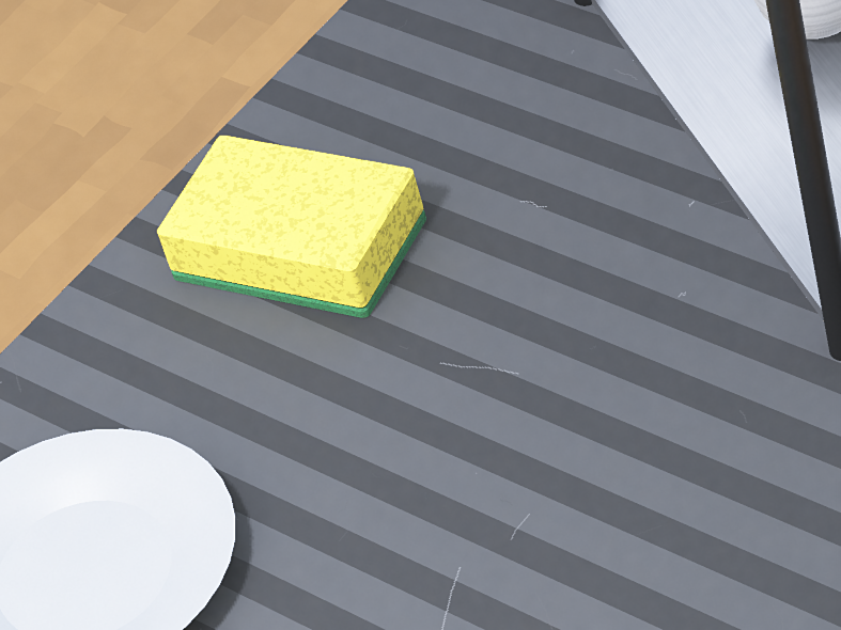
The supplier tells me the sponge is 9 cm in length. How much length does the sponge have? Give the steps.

Real span = 9.0 cm (your figure)
Answer: 9.0 cm
